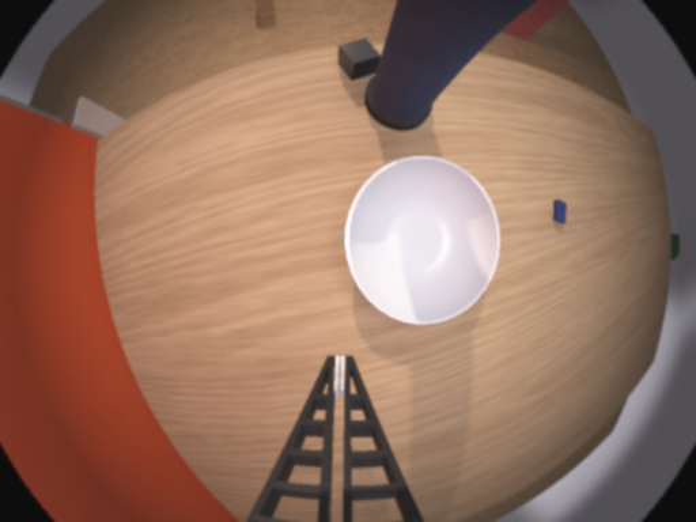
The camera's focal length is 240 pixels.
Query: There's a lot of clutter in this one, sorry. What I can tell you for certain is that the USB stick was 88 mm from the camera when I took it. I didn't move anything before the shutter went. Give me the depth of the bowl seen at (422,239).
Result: 289 mm
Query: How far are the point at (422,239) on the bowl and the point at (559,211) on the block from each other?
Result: 265 mm
